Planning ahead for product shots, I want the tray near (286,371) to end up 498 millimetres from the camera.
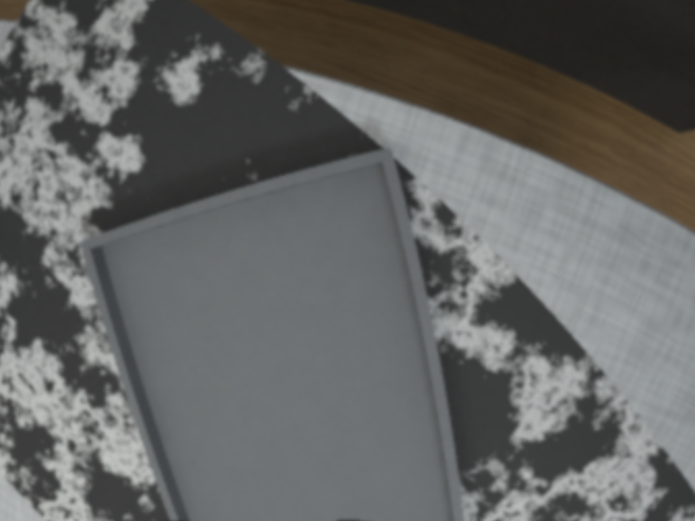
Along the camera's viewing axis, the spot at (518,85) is 1023 millimetres out.
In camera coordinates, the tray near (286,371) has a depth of 342 millimetres.
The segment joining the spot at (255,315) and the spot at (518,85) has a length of 883 millimetres.
